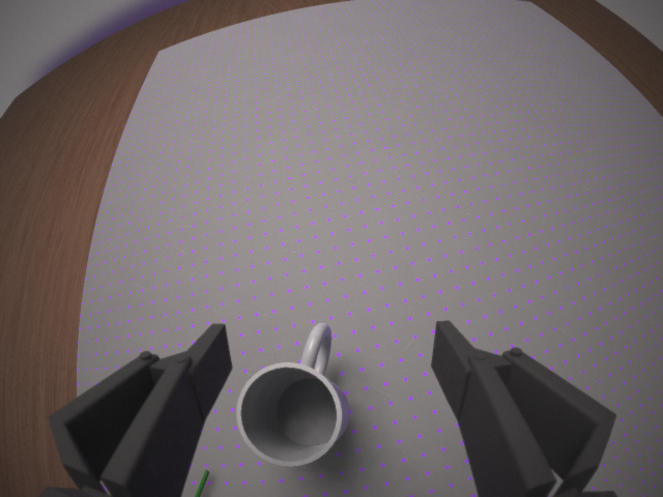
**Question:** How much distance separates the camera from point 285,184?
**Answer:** Along the camera's viewing axis, point 285,184 is 36.8 cm out.

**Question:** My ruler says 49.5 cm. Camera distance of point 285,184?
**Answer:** Point 285,184 has a depth from the camera of 49.5 cm.

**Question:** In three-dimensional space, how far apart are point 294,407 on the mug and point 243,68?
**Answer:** The distance from point 294,407 on the mug to point 243,68 is 73.9 cm.

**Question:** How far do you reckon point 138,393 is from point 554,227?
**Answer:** Taking depth into account, point 138,393 and point 554,227 are 52.5 cm apart.

